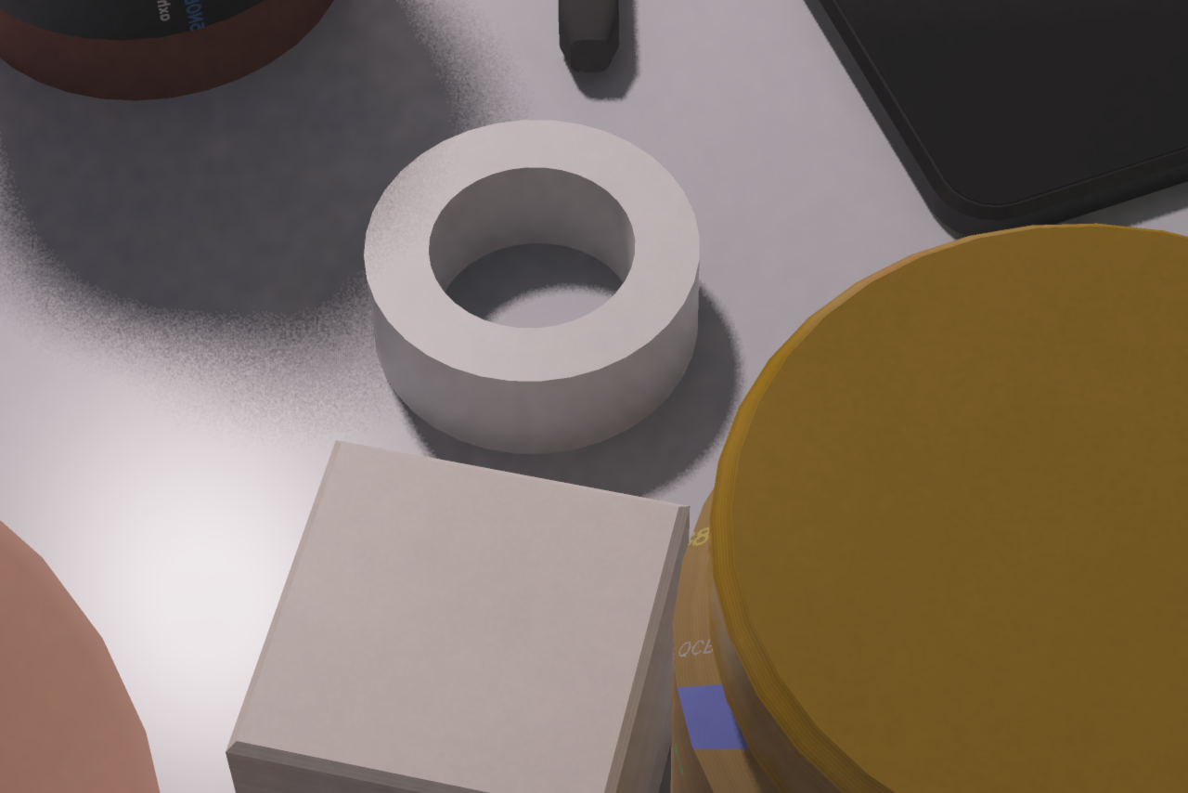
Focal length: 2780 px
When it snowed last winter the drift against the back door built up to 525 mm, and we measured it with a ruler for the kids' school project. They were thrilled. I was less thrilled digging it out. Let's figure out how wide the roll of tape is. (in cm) 5.1 cm.
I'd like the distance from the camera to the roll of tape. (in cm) 44.7 cm.
